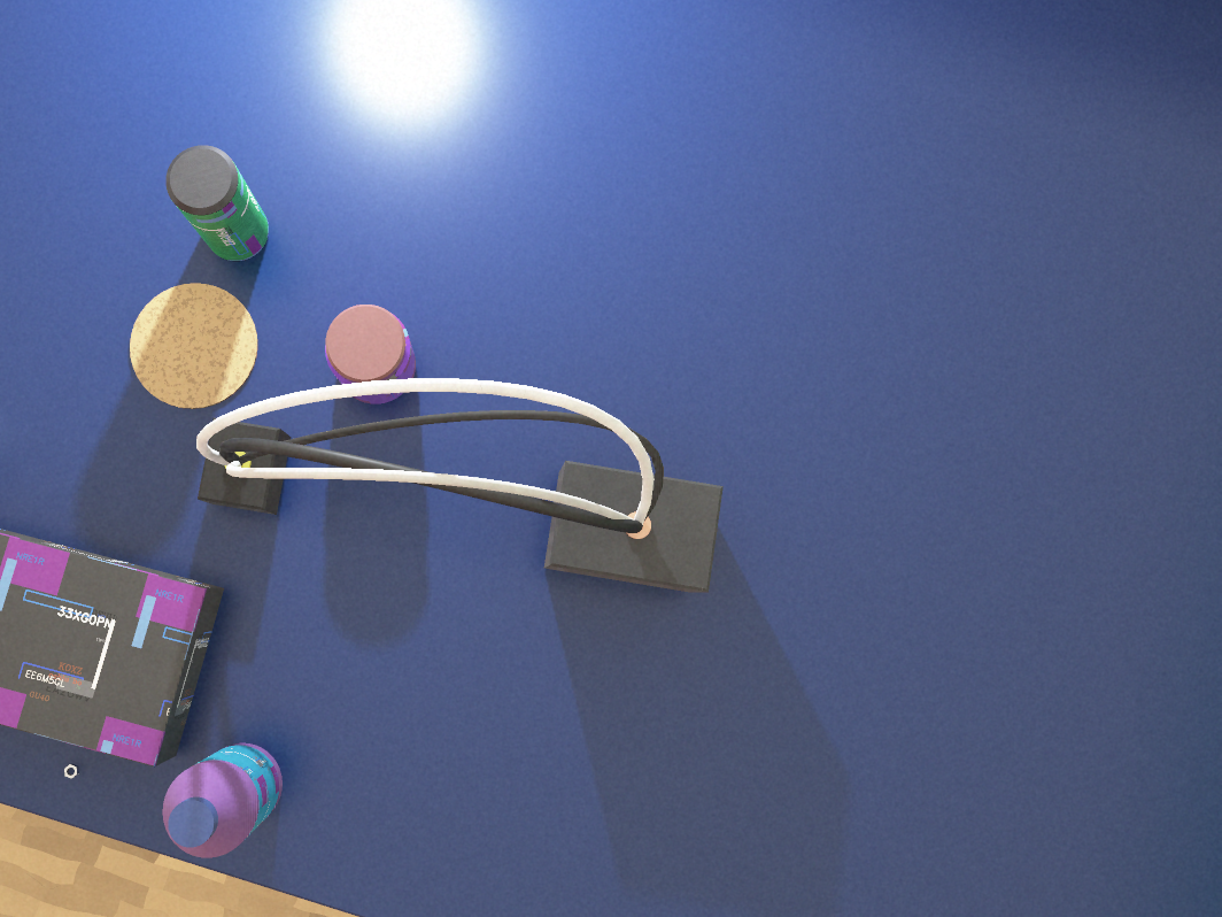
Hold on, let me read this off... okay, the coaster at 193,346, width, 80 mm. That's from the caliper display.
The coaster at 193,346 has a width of 80 mm.
